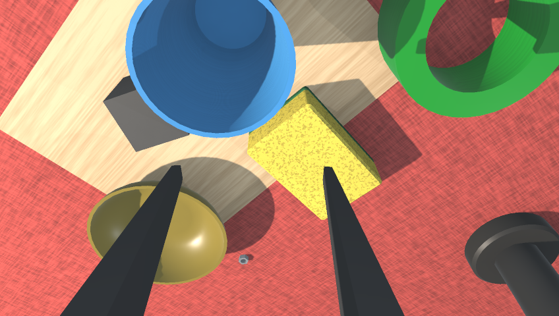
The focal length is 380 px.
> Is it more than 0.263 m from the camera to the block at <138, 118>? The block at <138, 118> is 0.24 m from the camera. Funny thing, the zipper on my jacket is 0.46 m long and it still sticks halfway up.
No
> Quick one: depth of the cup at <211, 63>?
The camera depth at the cup at <211, 63> is 0.23 m.
